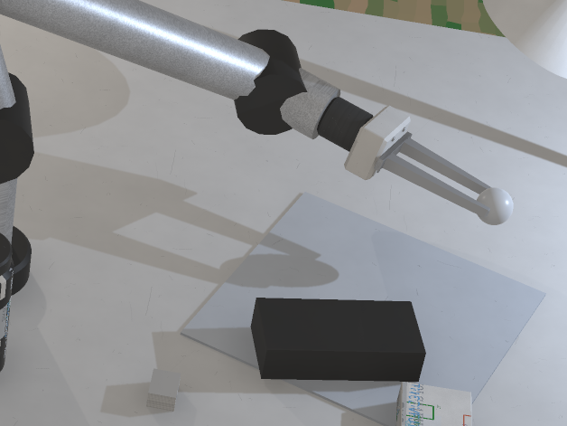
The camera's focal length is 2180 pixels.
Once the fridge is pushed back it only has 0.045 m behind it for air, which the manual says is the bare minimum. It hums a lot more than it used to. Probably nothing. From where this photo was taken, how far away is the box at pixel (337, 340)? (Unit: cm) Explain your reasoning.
Physical size ≈ 16.2 cm
Opposite edges: (252, 338), (421, 341)
Size in the image = √((421 − 252)² + (341 − 338)²) = 169 px
Depth = focal length × physical size ÷ size in the image = 2180 × 16.2 ÷ 169 = 209.0 cm
